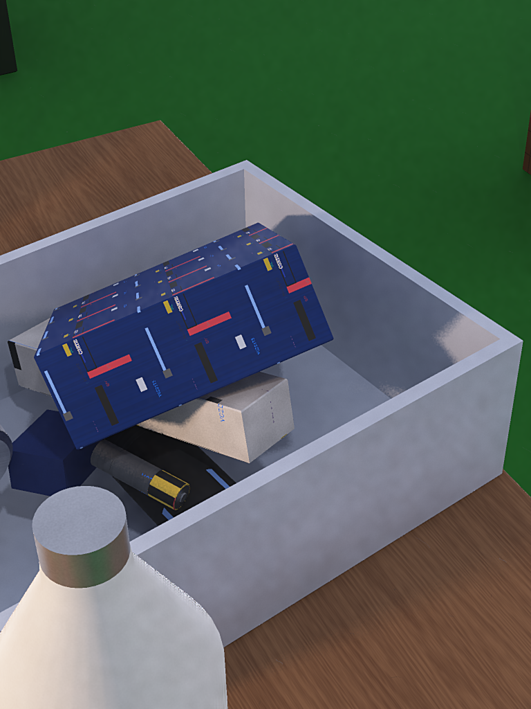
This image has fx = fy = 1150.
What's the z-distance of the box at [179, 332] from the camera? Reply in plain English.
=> It's about 0.687 metres away.
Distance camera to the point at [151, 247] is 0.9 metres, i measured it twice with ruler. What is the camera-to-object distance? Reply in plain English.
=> It's 0.9 metres away.
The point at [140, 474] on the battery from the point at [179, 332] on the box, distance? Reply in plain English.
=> 0.098 metres
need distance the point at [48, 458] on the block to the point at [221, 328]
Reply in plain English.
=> I get 0.143 metres.
